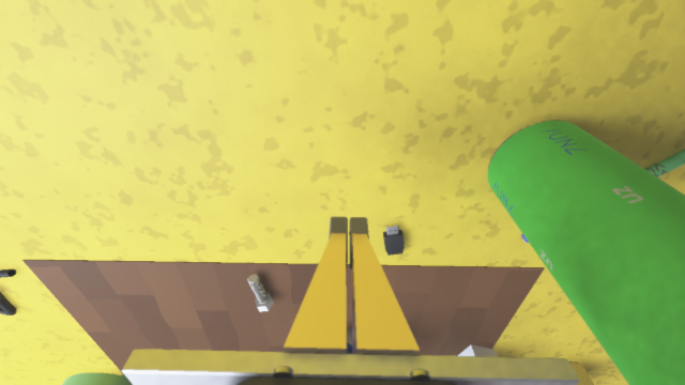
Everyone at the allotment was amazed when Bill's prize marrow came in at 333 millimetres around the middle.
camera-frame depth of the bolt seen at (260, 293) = 230 millimetres
